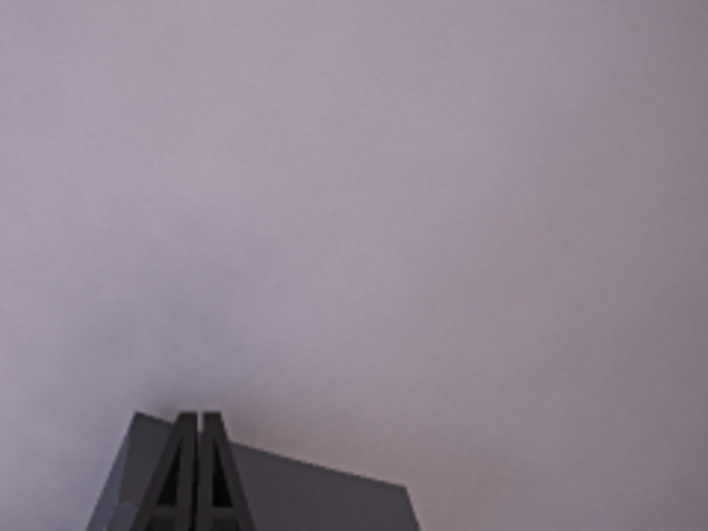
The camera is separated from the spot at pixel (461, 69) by 12.1 cm.
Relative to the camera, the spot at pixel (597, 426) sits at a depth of 17.3 cm.
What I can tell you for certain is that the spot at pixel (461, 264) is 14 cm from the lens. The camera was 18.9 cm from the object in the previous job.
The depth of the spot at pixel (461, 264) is 14 cm.
